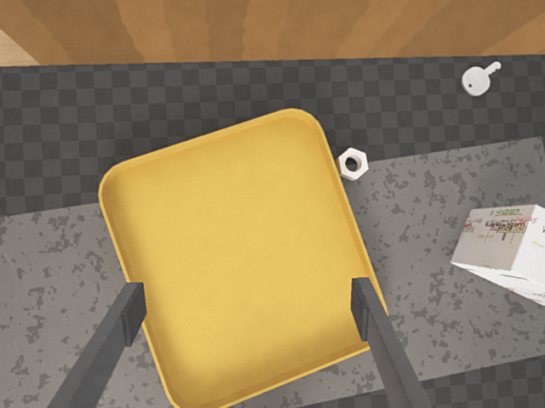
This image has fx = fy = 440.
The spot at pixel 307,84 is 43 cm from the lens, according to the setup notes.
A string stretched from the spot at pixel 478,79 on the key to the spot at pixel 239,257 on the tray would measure 30.2 cm.
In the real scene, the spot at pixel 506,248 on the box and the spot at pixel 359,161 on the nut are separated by 14.7 cm, point to point.
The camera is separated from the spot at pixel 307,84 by 43 cm.
